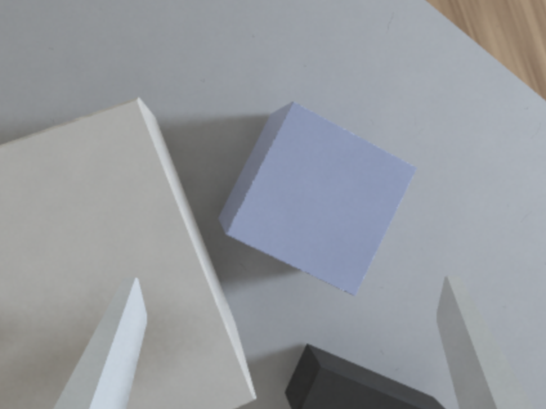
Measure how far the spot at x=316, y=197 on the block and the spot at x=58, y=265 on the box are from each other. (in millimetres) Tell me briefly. roughly 85 mm
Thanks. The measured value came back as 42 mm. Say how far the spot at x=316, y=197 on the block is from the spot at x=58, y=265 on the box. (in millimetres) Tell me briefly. It comes to 42 mm.
